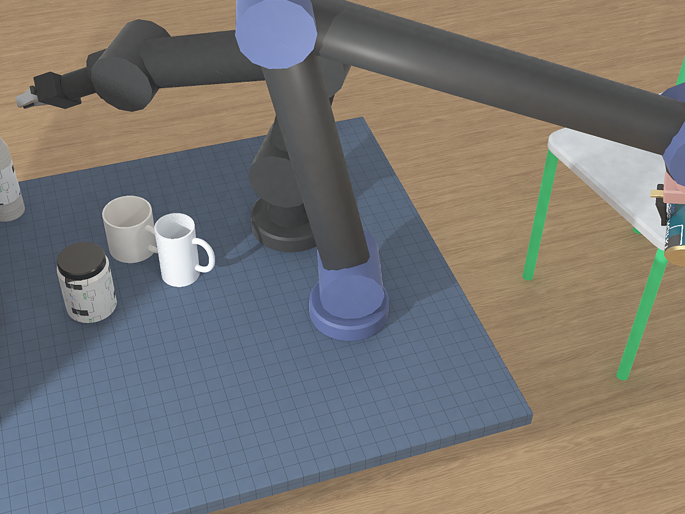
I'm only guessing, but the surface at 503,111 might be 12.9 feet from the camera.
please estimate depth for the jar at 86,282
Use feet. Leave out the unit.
5.2
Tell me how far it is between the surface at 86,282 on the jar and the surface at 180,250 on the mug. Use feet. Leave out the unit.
0.5
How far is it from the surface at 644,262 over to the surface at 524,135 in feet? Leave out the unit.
2
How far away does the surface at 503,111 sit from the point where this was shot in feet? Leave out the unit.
10.5
